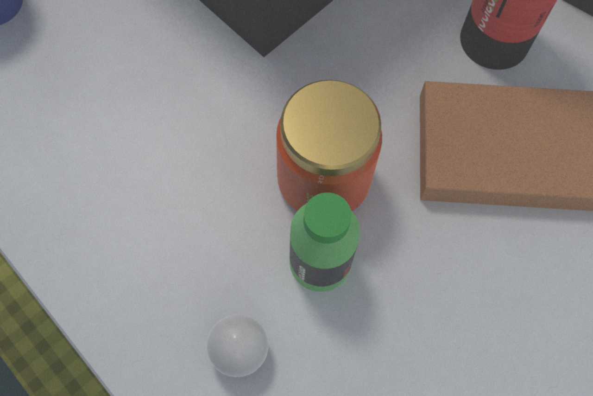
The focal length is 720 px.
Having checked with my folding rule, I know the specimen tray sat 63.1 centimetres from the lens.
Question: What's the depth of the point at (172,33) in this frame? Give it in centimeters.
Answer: 62.2 centimeters.

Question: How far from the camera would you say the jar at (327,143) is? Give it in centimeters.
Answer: 47.9 centimeters.

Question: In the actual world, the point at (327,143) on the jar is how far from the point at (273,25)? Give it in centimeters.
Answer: 15.4 centimeters.

